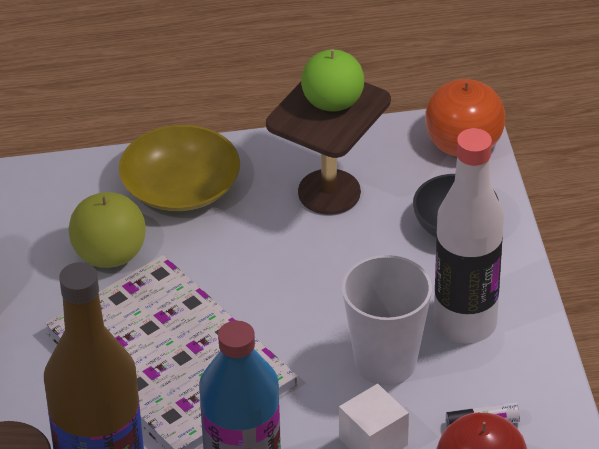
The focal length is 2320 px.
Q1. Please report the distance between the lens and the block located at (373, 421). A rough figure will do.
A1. Around 7 ft.

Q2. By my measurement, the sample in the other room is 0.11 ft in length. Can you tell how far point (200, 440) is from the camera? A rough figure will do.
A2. Estimated at 7 ft.

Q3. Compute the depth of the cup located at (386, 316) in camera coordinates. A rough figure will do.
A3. The camera is 7 ft from the cup located at (386, 316).

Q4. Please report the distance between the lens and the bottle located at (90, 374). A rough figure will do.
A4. Depth: 6 ft.

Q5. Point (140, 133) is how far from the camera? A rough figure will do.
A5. Estimated at 11 ft.

